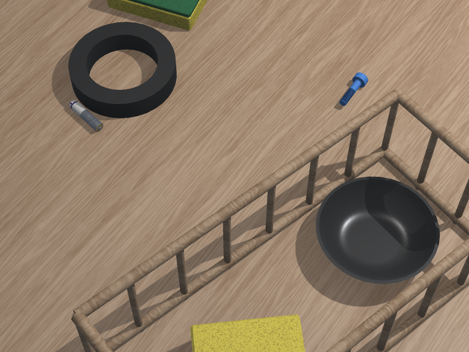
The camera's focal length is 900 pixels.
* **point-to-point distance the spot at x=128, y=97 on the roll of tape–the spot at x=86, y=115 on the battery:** 4.8cm.
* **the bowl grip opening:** 11.4cm.
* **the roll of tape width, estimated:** 11.2cm.
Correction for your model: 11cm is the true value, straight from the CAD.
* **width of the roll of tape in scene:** 11cm.
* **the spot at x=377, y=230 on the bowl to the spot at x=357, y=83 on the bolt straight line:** 17.2cm.
